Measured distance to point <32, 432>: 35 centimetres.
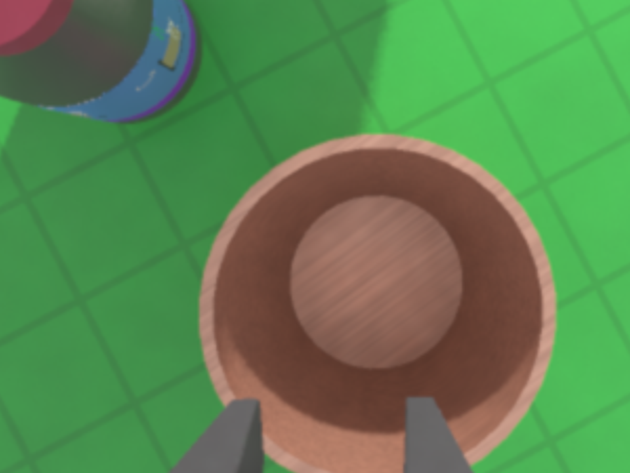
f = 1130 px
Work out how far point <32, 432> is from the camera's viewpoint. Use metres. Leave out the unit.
0.35
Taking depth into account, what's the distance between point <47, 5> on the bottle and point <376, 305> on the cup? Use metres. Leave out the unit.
0.158
